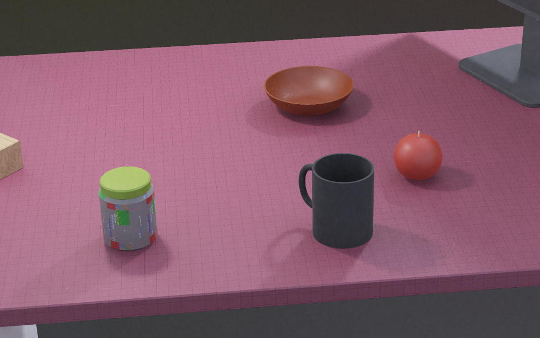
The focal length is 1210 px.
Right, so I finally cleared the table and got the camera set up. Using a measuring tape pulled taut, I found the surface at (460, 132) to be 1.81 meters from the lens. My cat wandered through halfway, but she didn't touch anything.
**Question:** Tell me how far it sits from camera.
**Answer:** 1.81 meters

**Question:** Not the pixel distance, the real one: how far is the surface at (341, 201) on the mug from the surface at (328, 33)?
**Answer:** about 2.29 meters

